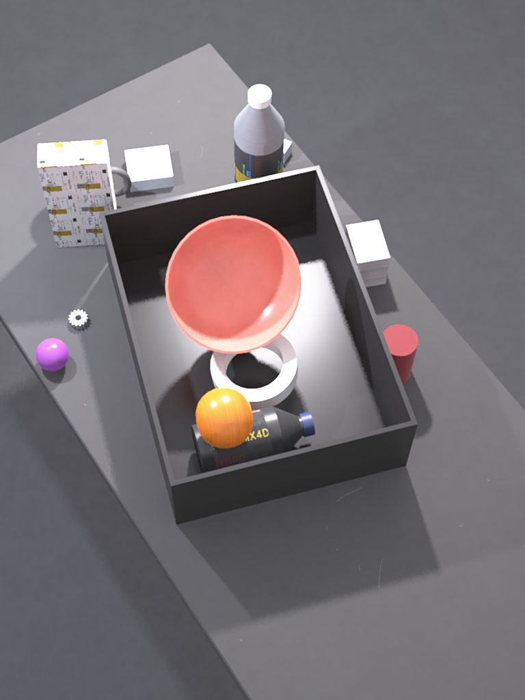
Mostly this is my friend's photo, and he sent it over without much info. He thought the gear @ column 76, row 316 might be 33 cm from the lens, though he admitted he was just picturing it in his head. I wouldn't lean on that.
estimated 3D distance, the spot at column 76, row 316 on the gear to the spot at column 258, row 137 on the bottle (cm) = 34
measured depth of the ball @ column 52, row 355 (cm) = 156
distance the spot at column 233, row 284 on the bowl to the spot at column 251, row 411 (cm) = 20
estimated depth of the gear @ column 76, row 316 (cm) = 163
